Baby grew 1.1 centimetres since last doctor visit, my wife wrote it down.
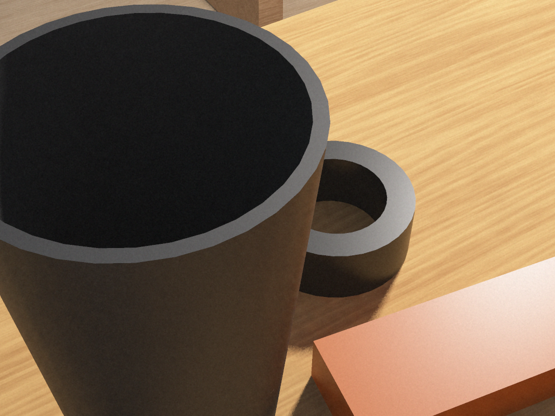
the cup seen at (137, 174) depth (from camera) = 20.1 centimetres.
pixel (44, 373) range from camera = 17.6 centimetres.
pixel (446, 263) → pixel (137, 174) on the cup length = 11.5 centimetres.
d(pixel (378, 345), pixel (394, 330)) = 0.7 centimetres.
